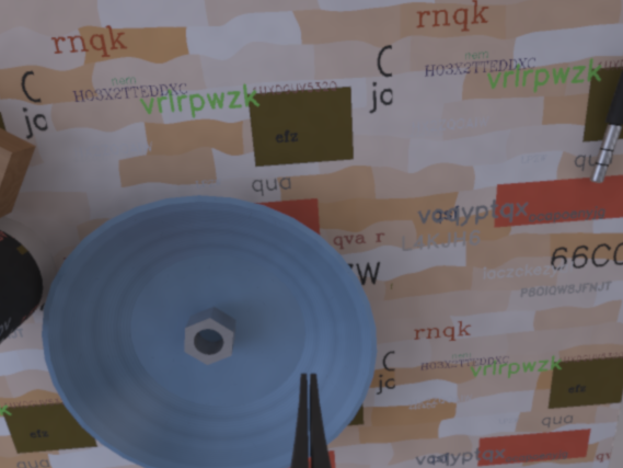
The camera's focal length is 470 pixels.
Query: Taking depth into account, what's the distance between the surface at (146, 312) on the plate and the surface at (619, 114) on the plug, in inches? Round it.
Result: 10 inches.
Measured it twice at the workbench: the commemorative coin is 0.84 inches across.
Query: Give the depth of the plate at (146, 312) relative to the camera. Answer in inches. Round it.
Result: 10 inches.
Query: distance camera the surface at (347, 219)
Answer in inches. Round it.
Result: 10 inches.
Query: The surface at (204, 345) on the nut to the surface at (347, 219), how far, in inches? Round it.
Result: 4 inches.
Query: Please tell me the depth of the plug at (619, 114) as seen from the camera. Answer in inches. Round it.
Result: 9 inches.
